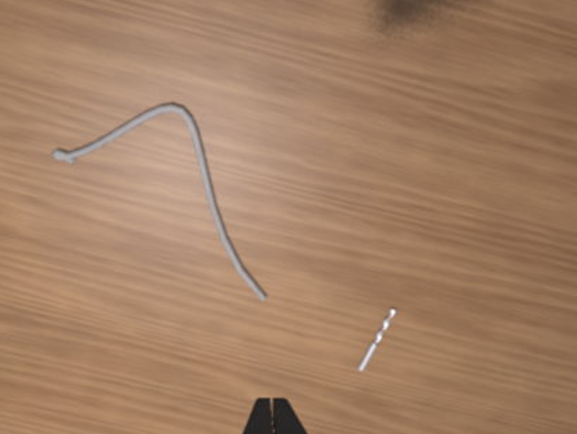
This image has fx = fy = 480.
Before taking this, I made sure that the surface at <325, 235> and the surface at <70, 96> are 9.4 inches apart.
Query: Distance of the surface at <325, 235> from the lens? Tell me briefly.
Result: 16.8 inches from the camera.
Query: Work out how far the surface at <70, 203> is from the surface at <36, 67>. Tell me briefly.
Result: Straight line: 4.4 inches.
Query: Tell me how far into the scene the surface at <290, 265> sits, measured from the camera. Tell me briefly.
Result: Depth: 17.1 inches.
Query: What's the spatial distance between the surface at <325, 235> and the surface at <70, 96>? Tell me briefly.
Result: It comes to 9.4 inches.
